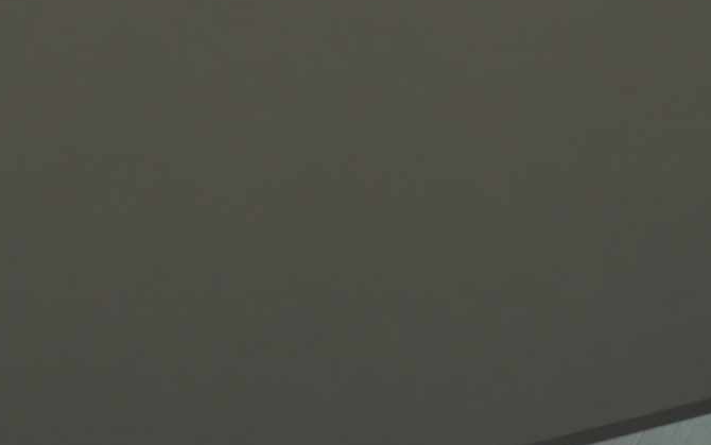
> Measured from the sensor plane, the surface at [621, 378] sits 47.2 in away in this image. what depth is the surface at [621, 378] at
47.2 in
